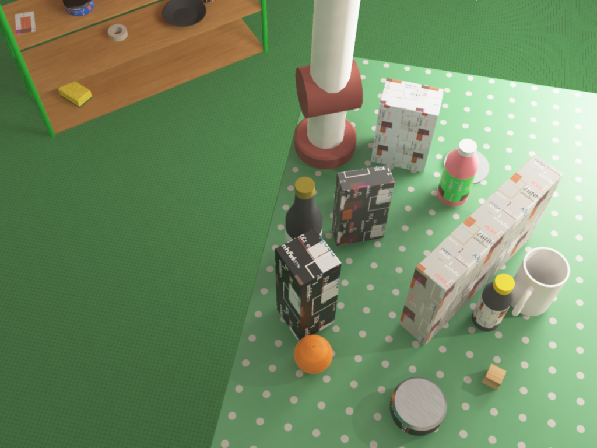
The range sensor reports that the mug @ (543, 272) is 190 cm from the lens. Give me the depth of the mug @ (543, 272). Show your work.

Depth ≈ 190.0 cm (as stated)
There's nothing to calculate: the depth is 190.0 cm.
